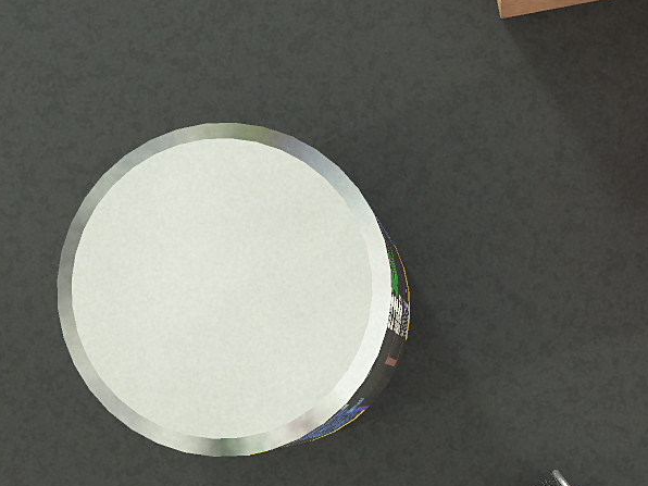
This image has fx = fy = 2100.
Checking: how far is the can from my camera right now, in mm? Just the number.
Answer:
460
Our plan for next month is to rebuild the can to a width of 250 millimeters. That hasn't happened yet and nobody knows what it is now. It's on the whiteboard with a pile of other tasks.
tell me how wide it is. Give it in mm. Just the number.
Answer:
73
